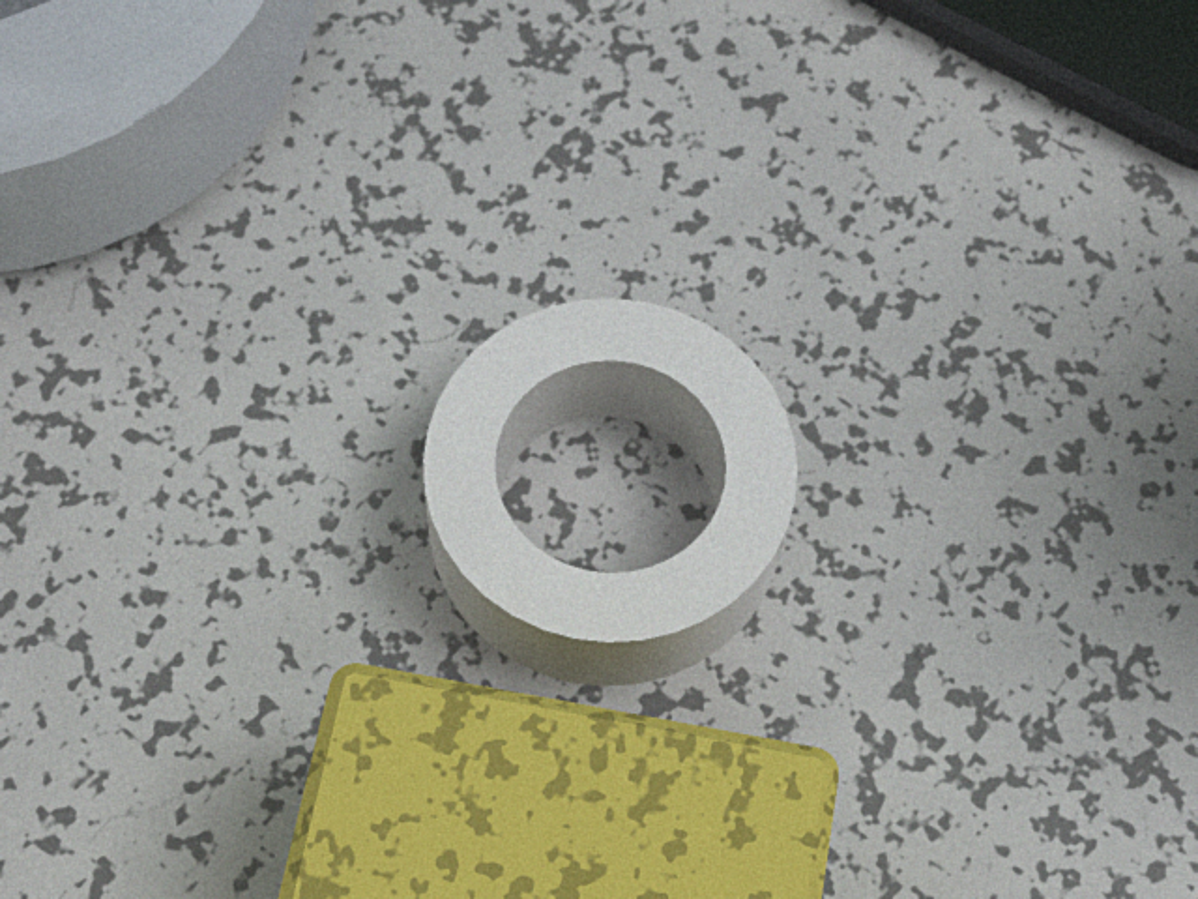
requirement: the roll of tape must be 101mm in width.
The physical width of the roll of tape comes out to 51mm.
